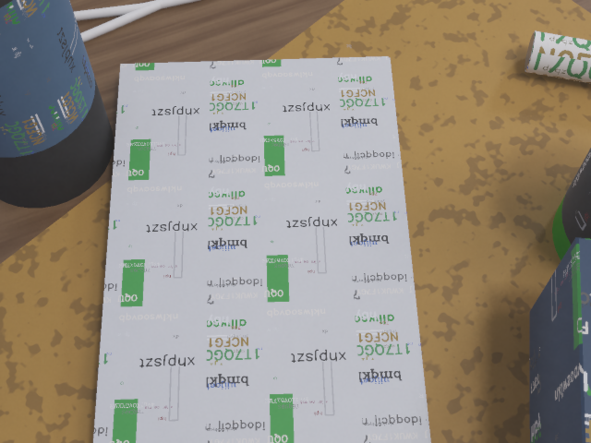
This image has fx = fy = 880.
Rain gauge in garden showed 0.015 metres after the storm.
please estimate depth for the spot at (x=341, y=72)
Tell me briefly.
It's roughly 0.385 metres from the lens.
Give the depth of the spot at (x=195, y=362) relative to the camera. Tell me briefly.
I'd estimate 0.324 metres.
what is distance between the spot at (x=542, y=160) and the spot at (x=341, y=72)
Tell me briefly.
Roughly 0.094 metres in a straight line.
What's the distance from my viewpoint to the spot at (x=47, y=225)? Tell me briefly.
It's roughly 0.364 metres from the lens.
